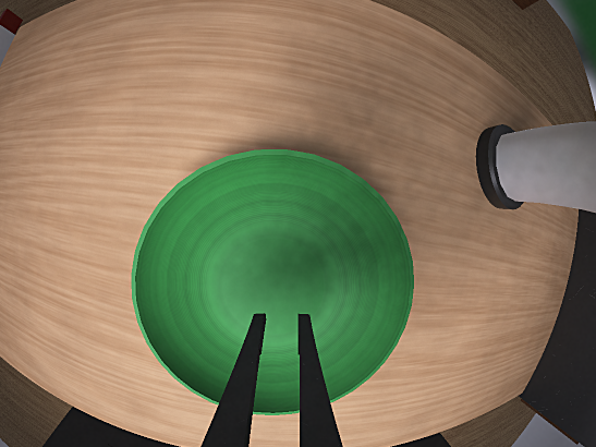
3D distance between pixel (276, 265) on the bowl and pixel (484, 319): 25.1 centimeters.
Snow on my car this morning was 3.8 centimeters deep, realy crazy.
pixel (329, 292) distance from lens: 17.3 centimeters.
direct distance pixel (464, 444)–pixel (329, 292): 284.4 centimeters.
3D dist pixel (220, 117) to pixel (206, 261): 10.2 centimeters.
